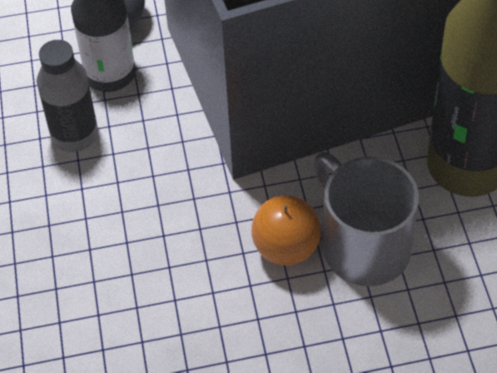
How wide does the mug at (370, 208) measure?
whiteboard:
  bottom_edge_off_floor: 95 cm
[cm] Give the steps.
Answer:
Distance ≈ 101.4 cm
Endpoints: (324, 219), (415, 219)
Size in the image = 415 − 324 = 91 px
Focal length ≈ 1230 px
Actual size = distance × size in the image ÷ focal length = 101.4 × 91 ÷ 1230 = 7.5 cm
